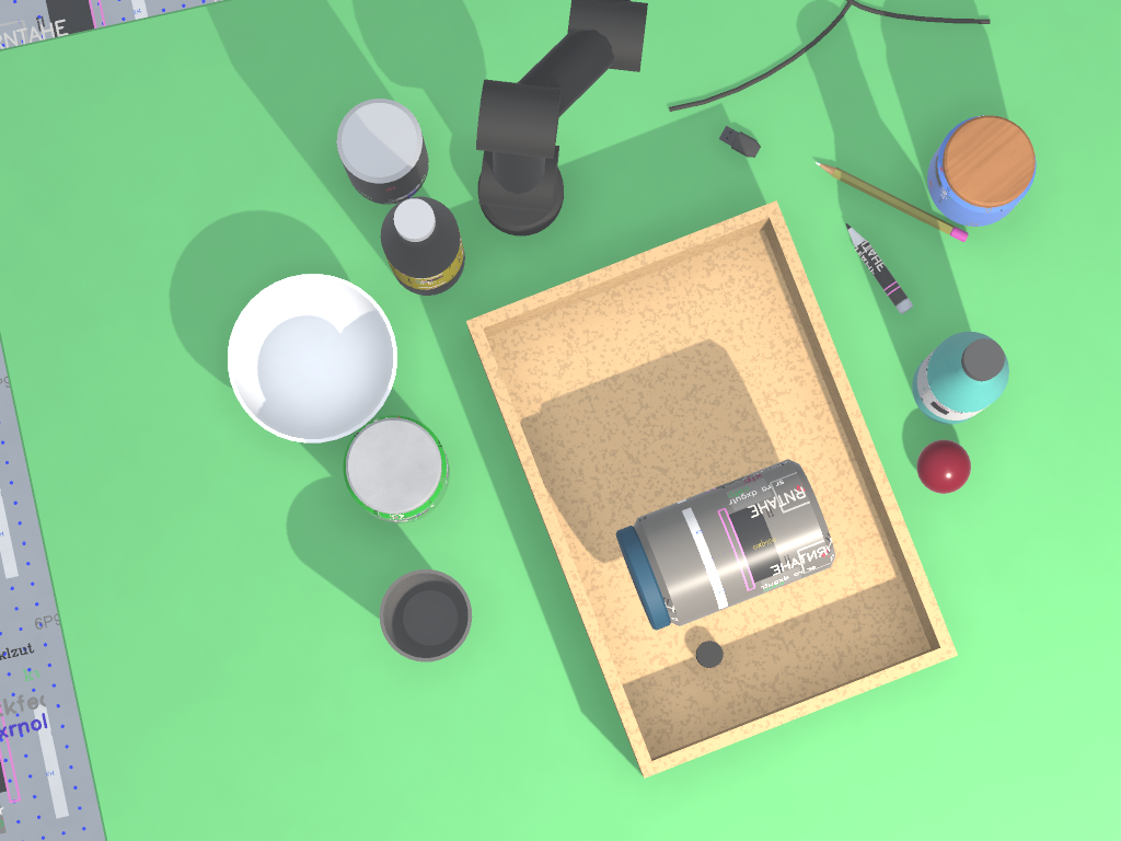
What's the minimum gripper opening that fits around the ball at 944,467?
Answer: 4 cm
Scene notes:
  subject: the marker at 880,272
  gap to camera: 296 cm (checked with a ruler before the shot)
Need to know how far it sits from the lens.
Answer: 296 cm
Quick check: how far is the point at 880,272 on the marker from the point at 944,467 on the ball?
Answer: 18 cm
